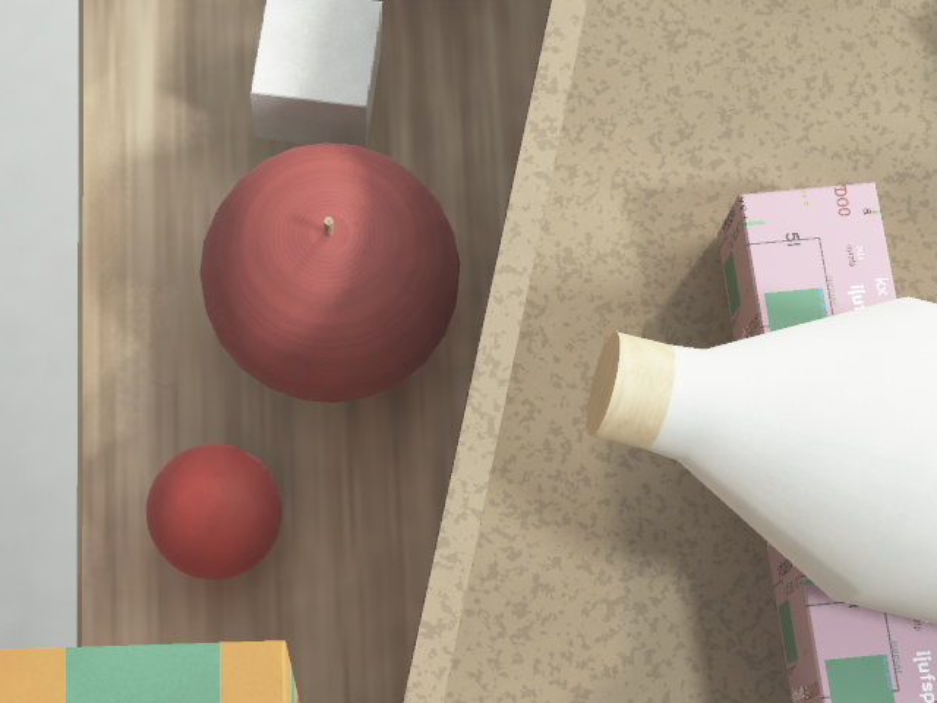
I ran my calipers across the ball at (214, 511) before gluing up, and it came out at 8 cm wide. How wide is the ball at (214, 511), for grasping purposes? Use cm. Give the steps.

Real span = 8.0 cm (as stated)
There's nothing to calculate: the width is 8.0 cm.
